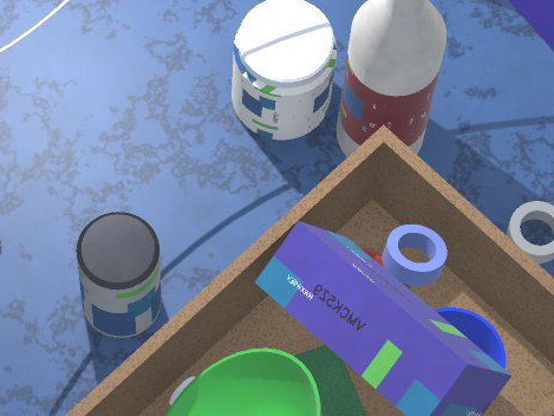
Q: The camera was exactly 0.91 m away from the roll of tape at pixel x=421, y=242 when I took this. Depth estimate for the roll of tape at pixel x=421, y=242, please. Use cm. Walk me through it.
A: Depth = 91.0 cm, as given
Answer: 91.0 cm
